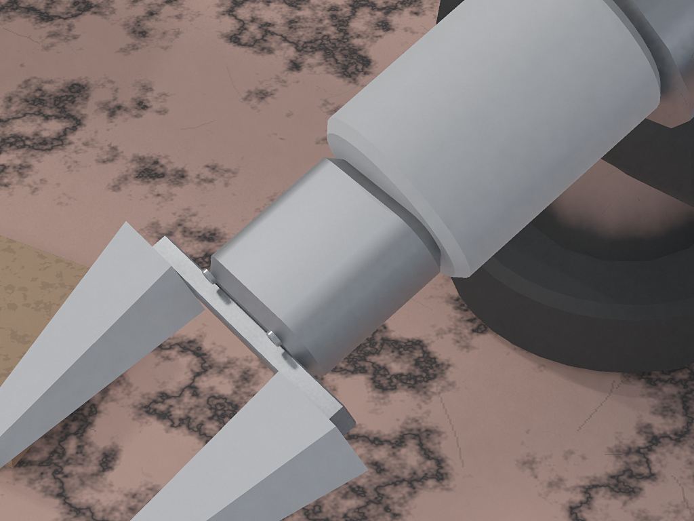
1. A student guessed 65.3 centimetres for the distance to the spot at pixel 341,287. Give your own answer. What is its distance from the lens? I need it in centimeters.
51.9
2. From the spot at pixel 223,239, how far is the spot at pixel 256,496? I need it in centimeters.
30.6
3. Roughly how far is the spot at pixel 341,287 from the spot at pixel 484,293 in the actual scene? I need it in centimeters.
22.9
